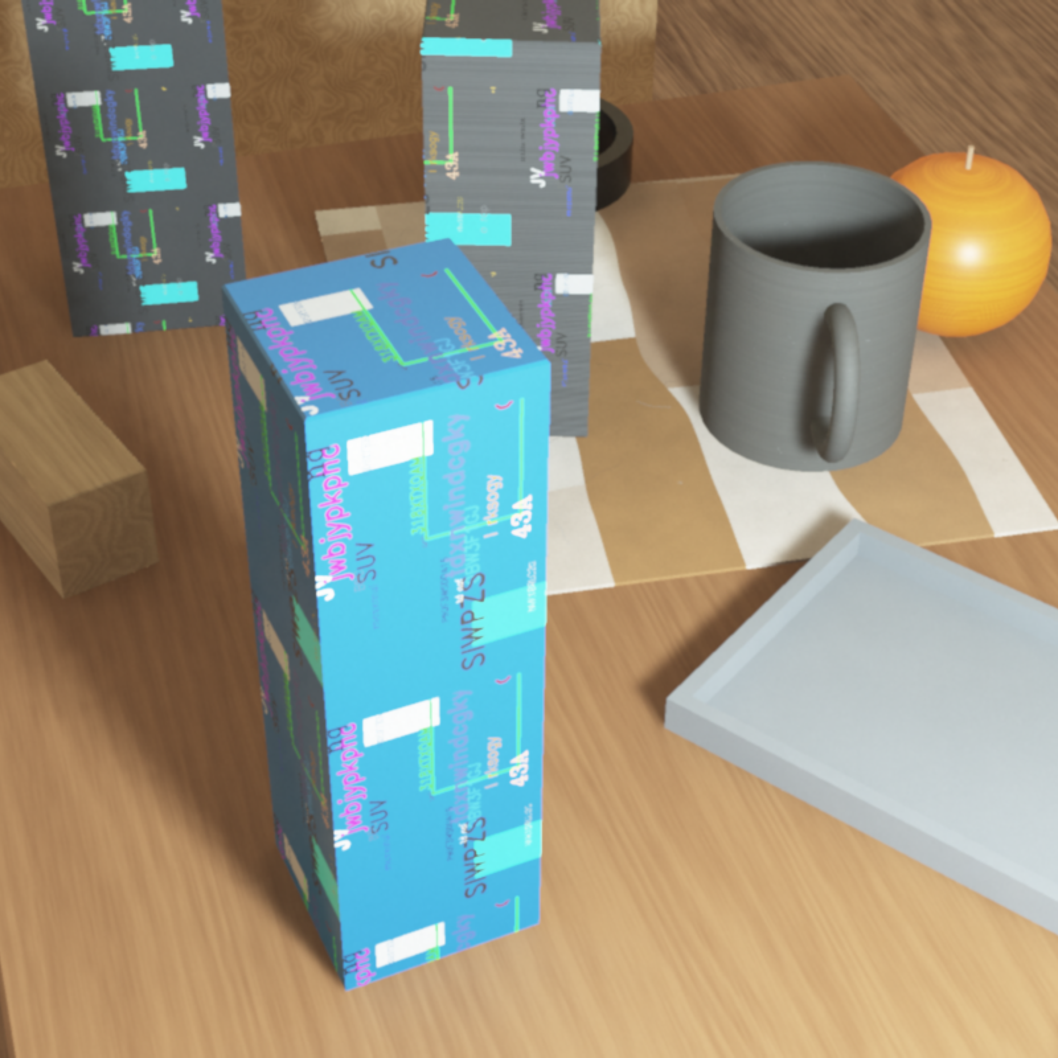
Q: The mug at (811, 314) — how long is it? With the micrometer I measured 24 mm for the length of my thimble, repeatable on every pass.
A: 128 mm
